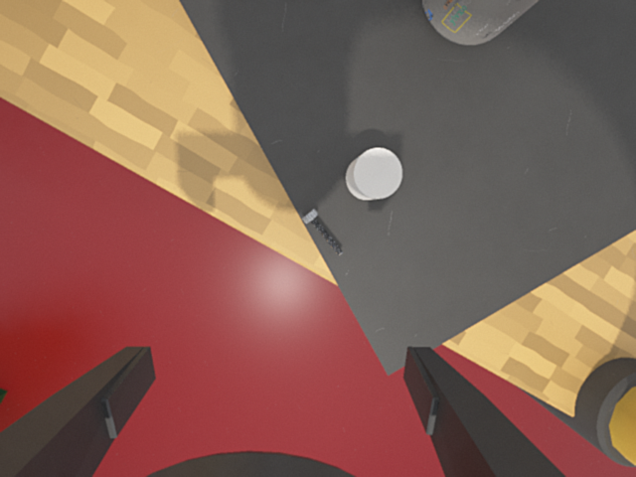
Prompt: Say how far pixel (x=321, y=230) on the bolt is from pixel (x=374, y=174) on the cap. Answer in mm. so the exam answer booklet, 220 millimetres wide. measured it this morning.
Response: Approx. 54 millimetres

